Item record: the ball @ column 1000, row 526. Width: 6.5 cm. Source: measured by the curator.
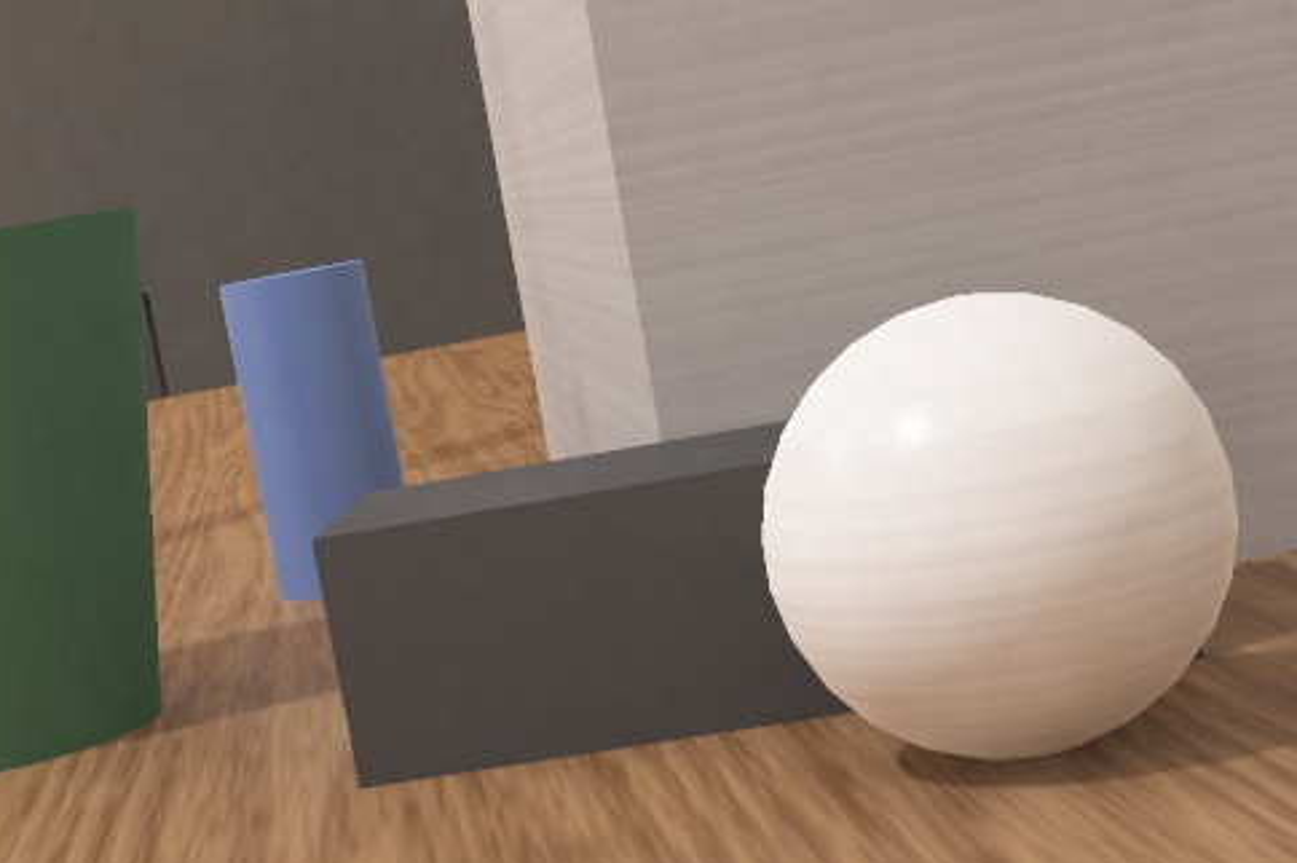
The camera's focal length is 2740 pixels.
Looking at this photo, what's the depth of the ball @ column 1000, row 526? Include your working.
Actual size ~ 6.5 cm, as given
Endpoints: (834, 692), (1168, 359)
Apparent size = sqrt((1168 - 834)**2 + (692 - 359)**2) = 472 px
Depth = focal length * actual size / apparent size = 2740 * 6.5 / 472 = 37.7 cm
